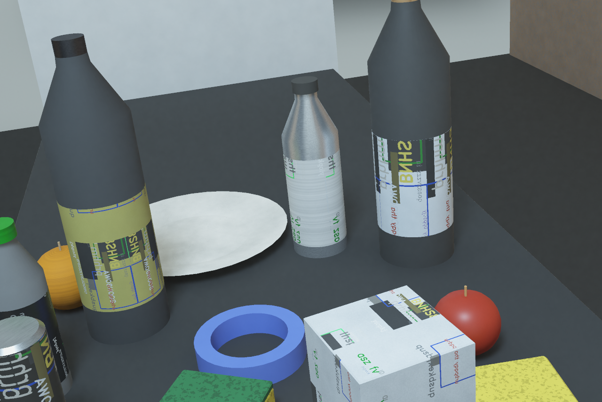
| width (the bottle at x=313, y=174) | 7 centimetres |
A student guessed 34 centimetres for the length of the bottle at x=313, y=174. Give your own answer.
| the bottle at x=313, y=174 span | 22 centimetres |
